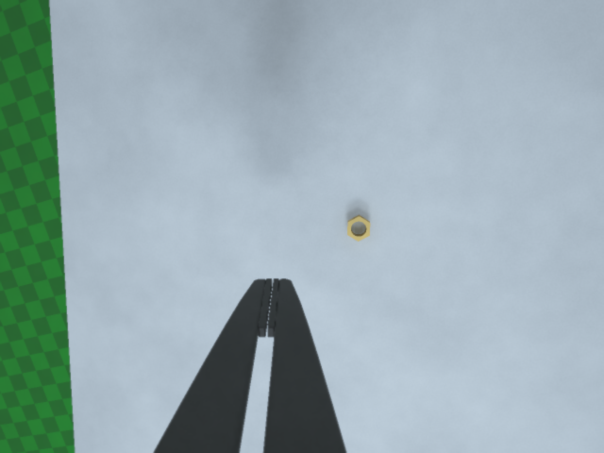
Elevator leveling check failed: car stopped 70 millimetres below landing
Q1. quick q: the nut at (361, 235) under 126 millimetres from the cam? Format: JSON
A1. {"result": false}

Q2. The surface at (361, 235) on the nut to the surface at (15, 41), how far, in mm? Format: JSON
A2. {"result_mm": 247}

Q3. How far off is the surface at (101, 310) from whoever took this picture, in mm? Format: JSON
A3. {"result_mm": 241}

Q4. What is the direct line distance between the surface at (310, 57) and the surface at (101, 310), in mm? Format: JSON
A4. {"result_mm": 216}

